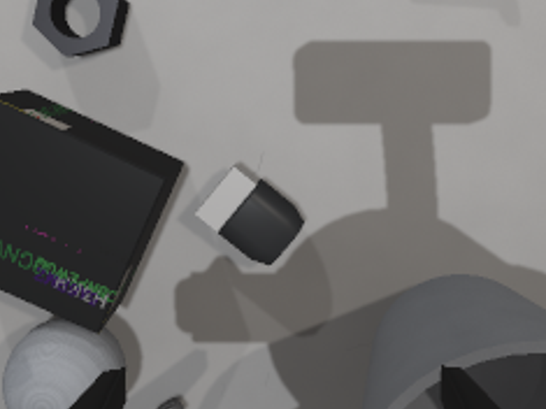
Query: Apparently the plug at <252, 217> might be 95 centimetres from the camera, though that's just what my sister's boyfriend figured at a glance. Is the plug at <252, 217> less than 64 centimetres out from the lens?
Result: Yes
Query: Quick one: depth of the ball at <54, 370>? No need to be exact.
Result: 21 centimetres
